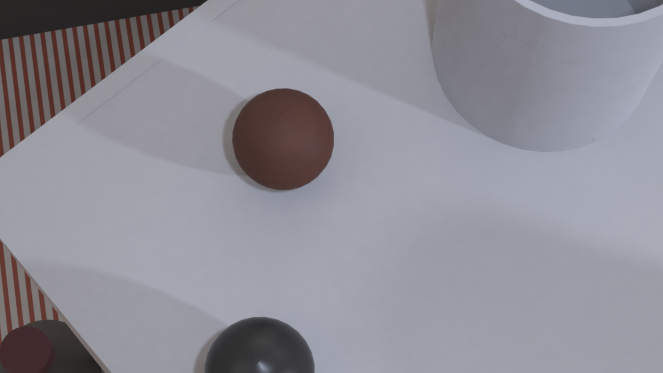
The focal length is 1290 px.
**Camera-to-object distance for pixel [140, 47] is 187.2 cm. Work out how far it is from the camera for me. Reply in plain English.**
Depth: 187.2 cm.

